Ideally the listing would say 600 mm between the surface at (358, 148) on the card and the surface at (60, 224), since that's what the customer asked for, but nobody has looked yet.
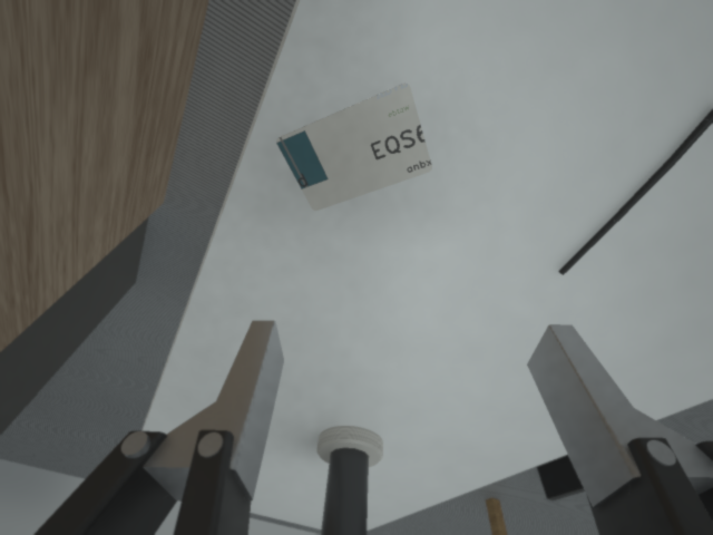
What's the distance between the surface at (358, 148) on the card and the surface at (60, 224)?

about 762 mm

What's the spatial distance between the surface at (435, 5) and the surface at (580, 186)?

about 139 mm

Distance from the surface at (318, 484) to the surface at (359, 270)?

about 490 mm

